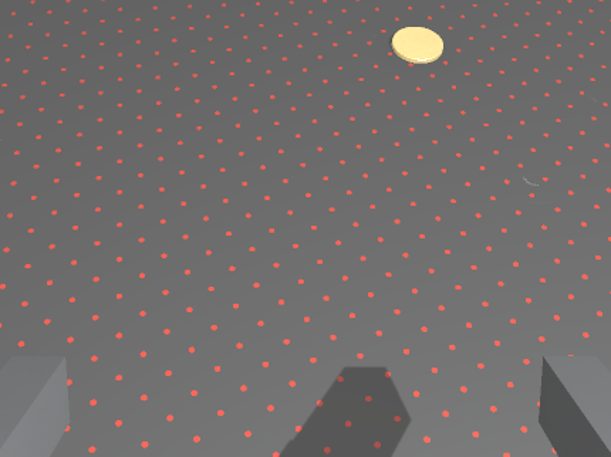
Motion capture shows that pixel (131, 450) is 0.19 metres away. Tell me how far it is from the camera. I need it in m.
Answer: It's 0.19 metres, as stated.
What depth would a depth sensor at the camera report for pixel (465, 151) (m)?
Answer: That's 0.252 metres.
